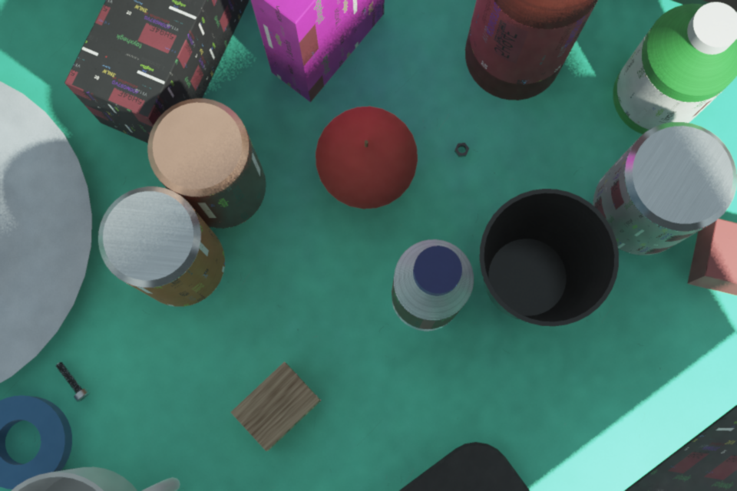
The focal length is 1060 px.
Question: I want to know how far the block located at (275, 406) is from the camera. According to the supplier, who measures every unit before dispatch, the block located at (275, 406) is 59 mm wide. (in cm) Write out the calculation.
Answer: Actual size ≈ 5.9 cm, as given
Endpoints: (249, 431), (302, 381)
Apparent size = √((302 - 249)² + (431 - 381)²) = 73 px
Depth = focal length × actual size / apparent size = 1060 × 5.9 / 73 = 85.7 cm
